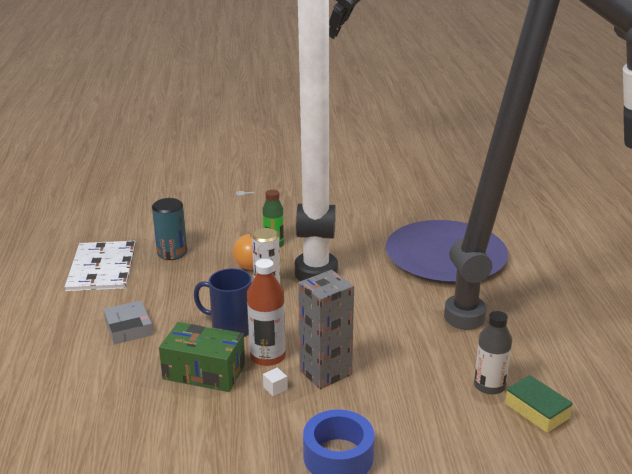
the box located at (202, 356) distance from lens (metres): 1.39
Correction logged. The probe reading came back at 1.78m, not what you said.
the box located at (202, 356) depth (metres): 1.78
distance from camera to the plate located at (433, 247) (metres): 2.34
